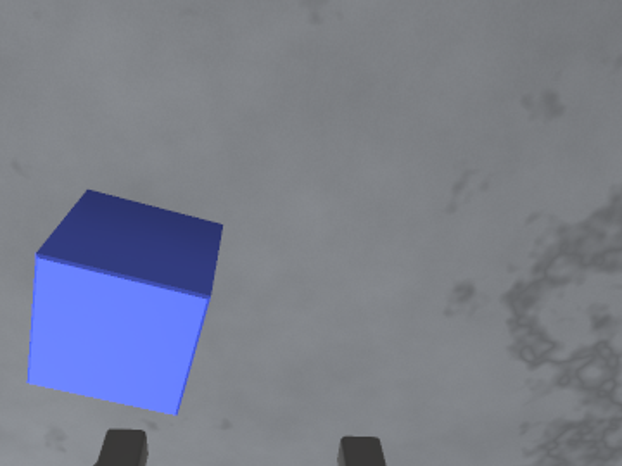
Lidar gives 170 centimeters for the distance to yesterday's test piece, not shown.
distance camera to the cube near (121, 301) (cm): 15.5
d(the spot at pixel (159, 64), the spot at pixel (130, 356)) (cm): 9.9
